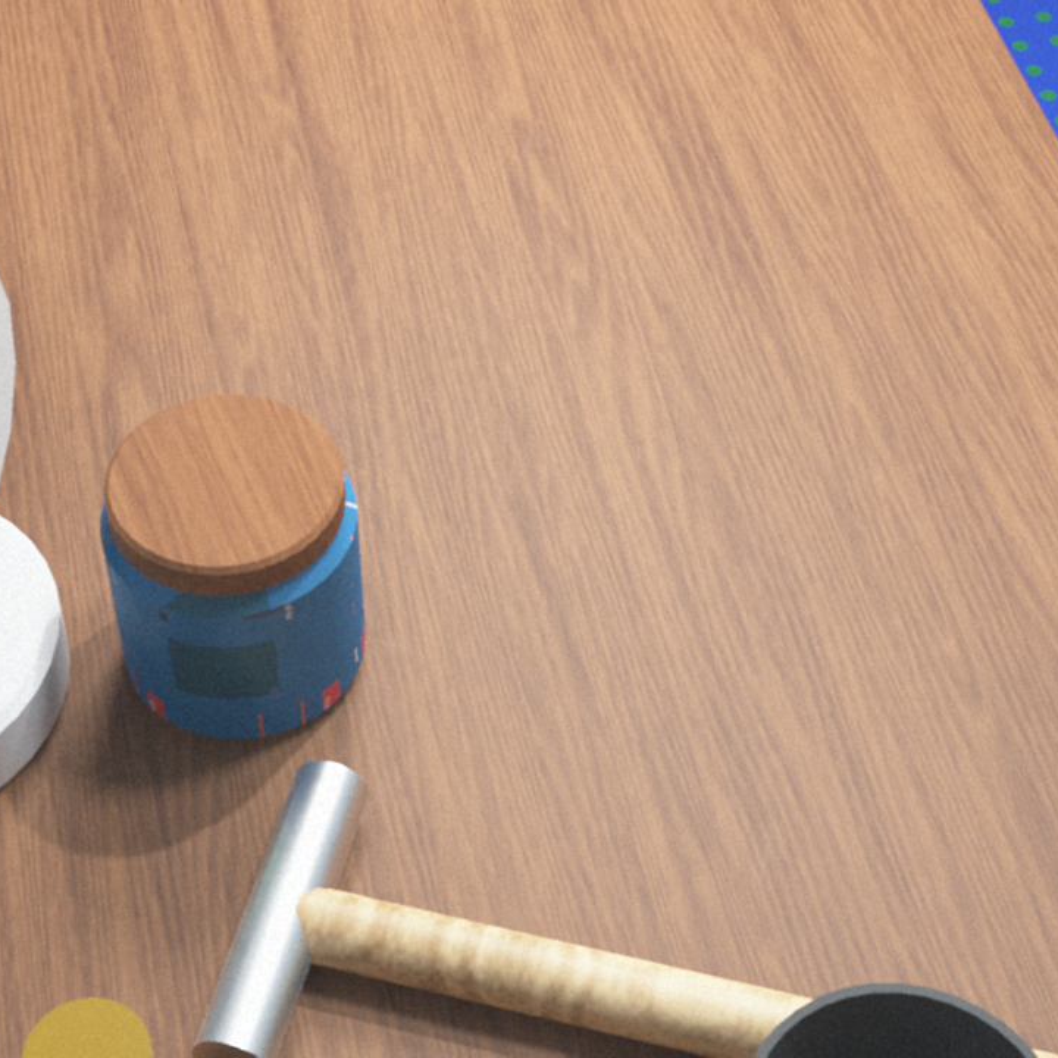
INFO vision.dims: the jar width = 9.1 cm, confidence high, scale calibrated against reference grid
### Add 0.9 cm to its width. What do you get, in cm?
10 cm

